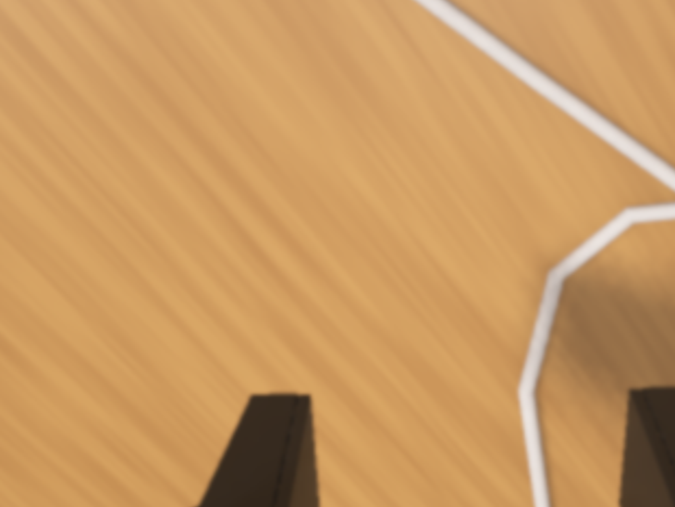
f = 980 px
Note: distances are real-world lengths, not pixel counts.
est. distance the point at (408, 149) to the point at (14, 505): 5in
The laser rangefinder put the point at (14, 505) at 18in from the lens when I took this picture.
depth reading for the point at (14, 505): 18in
